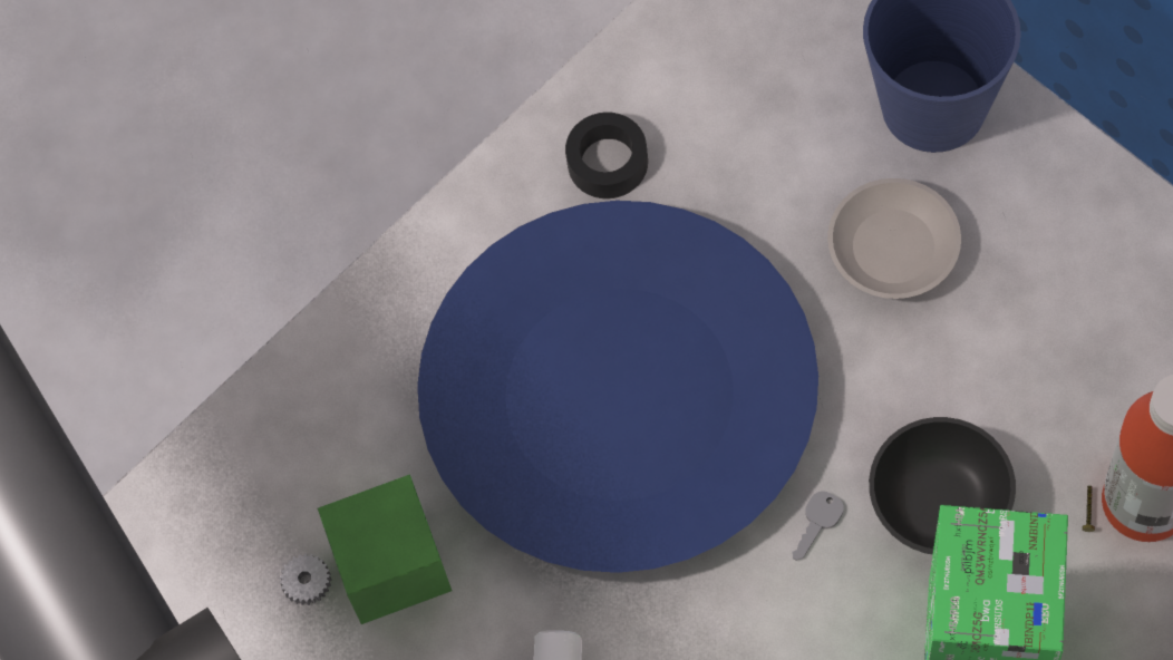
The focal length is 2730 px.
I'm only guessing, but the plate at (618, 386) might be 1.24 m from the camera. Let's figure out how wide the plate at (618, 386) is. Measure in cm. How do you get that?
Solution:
Depth ≈ 157.8 cm
Edges: (418, 406), (816, 366)
Size in pixels = √((816 - 418)² + (406 - 366)²) = 400 px
Physical size = depth · size in pixels / focal length = 157.8 · 400 / 2730 = 23.1 cm
